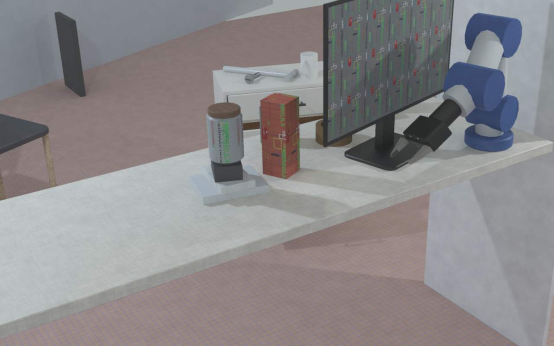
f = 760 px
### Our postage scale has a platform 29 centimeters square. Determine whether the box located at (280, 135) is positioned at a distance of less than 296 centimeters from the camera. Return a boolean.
True

